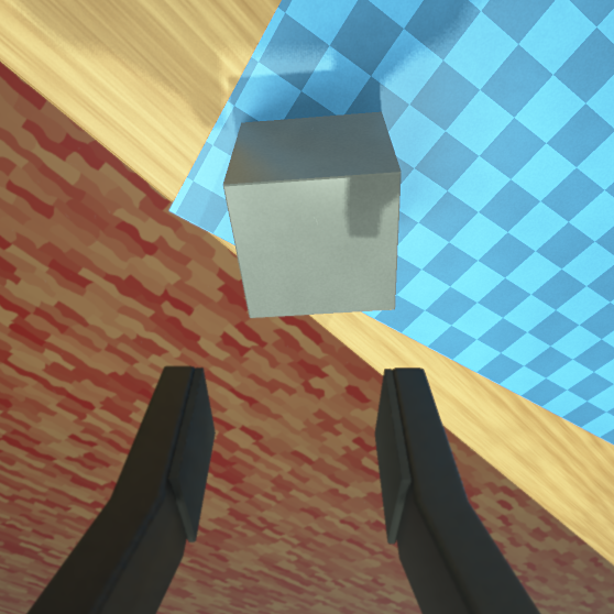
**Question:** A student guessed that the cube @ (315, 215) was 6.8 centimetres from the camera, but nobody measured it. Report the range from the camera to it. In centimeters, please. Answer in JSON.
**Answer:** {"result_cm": 13.6}

